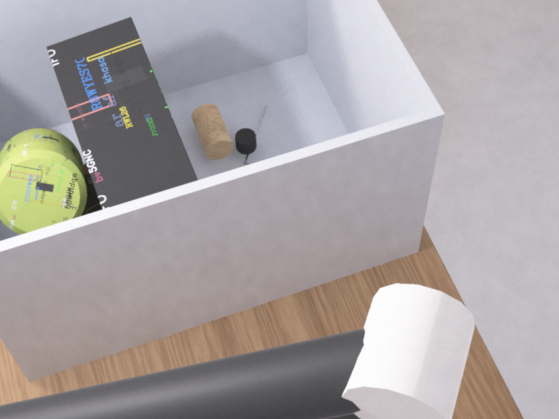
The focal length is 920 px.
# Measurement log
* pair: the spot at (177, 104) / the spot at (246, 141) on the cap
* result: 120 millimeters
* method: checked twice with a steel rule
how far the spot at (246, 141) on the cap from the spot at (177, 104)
A string stretched from the spot at (246, 141) on the cap to the spot at (177, 104) would measure 120 millimeters.
